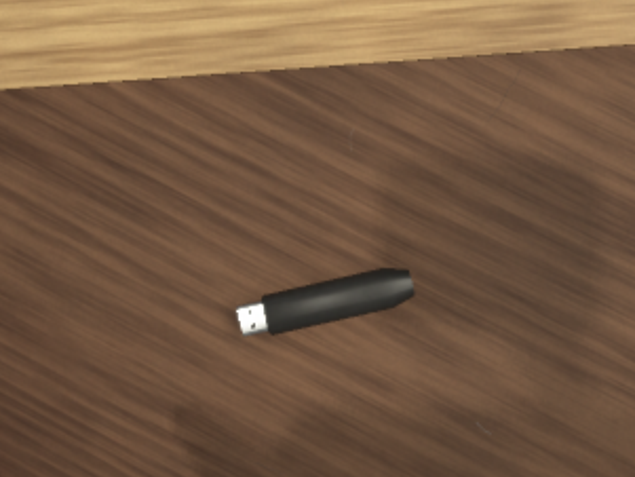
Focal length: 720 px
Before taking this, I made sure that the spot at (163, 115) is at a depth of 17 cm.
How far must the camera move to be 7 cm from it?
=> 10 cm.
